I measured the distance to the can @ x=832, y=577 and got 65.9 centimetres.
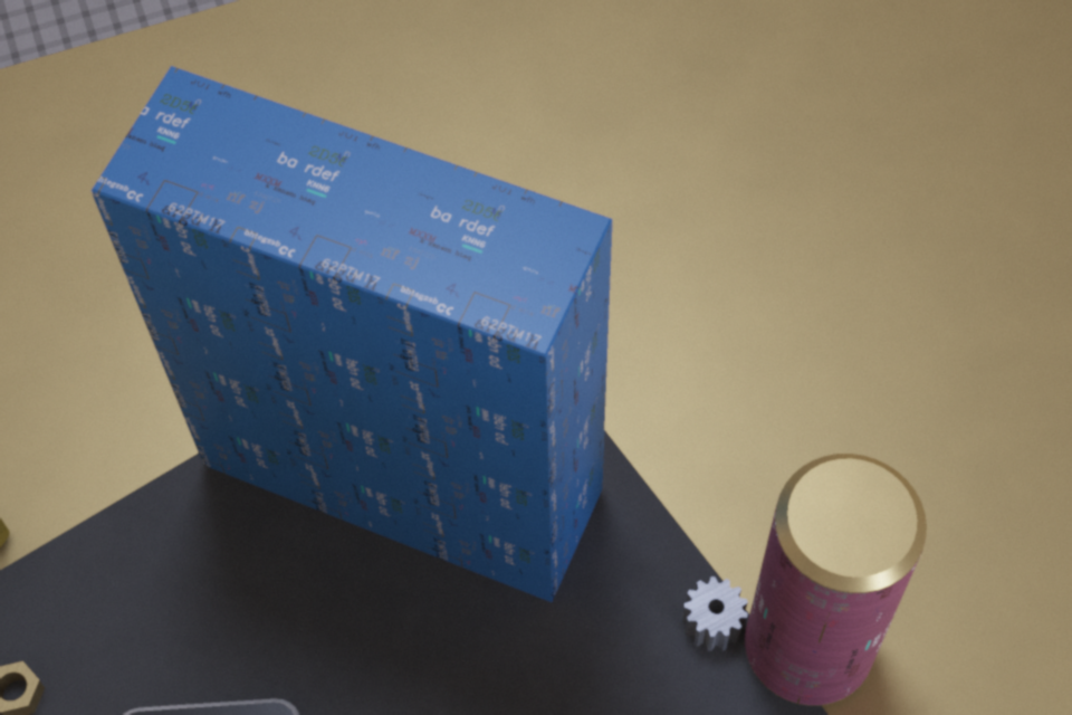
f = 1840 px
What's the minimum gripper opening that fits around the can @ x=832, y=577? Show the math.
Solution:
Distance from the camera = 65.9 cm (given)
Endpoints: (763, 562), (901, 597)
Apparent size = √((901 − 763)² + (597 − 562)²) = 142 px
Actual size = distance from the camera × apparent size ÷ focal length = 65.9 × 142 ÷ 1840 = 5.1 cm
